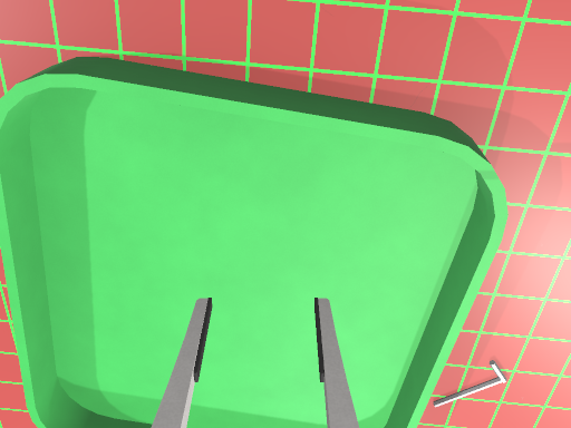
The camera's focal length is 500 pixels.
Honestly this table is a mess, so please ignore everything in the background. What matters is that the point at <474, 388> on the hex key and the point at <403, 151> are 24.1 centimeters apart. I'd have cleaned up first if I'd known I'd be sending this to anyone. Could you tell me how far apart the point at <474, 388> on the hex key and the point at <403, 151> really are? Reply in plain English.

24.1 centimeters, going by the figure you gave.

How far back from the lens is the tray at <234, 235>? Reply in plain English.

The depth is 37.2 centimeters.

